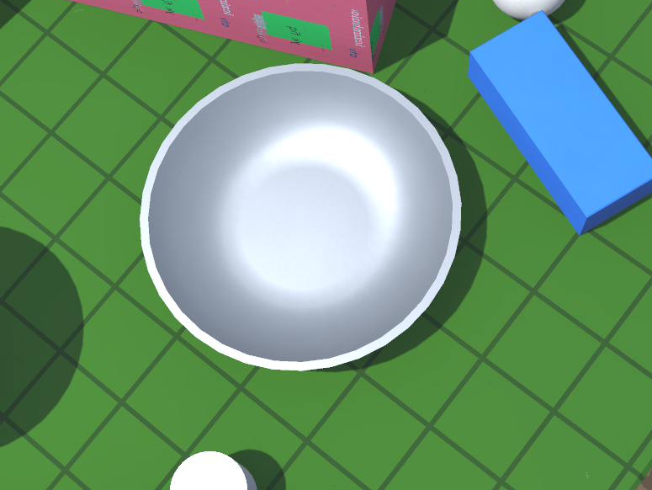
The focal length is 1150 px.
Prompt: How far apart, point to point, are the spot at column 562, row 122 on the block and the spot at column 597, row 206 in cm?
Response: About 3.3 cm.

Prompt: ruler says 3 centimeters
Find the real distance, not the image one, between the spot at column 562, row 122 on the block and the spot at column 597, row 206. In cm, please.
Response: 3 cm.

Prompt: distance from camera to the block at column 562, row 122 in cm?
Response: About 36.8 cm.

